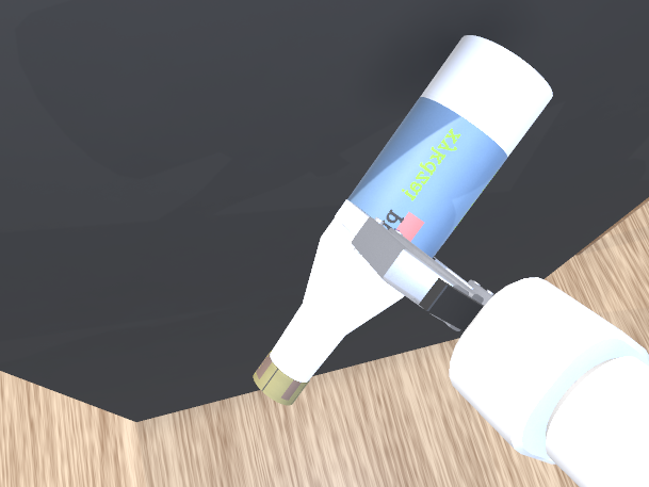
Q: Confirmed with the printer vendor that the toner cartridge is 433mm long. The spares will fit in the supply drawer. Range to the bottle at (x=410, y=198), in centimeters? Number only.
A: 30.7
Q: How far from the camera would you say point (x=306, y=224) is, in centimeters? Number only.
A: 51.9
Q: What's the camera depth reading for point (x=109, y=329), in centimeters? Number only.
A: 64.5
